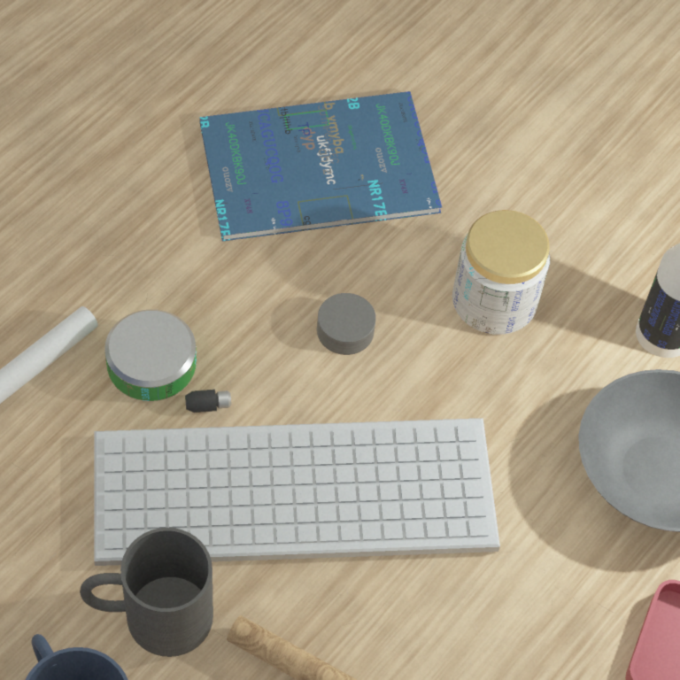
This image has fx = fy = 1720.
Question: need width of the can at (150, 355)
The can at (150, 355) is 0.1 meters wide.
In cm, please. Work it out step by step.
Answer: True span = 10.0 cm (your figure)
Answer: 10.0 cm
